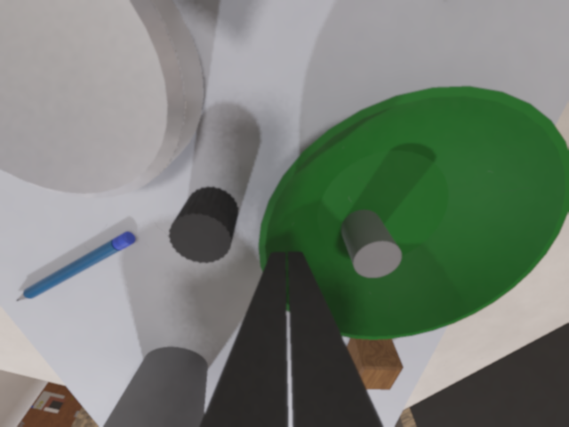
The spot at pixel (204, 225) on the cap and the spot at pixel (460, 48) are 131 mm apart.
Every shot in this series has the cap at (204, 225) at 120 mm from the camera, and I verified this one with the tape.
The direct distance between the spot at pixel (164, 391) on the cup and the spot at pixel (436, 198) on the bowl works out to 220 mm.
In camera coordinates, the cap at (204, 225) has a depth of 120 mm.
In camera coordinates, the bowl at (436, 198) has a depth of 144 mm.
